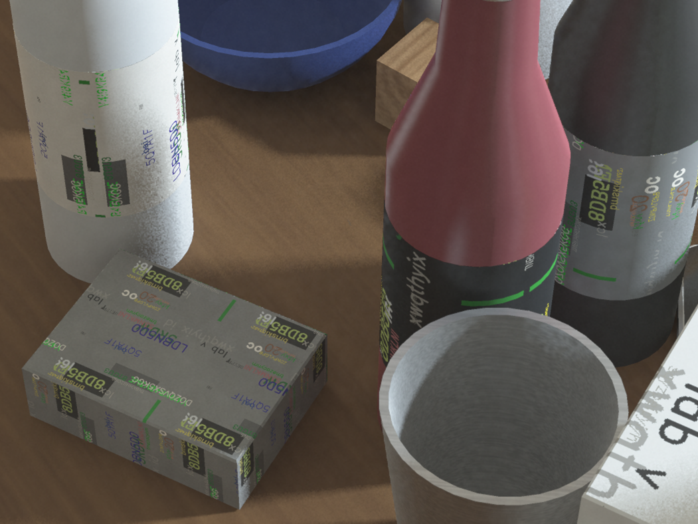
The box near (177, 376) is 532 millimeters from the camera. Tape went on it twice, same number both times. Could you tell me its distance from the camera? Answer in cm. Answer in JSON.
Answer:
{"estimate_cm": 53.2}
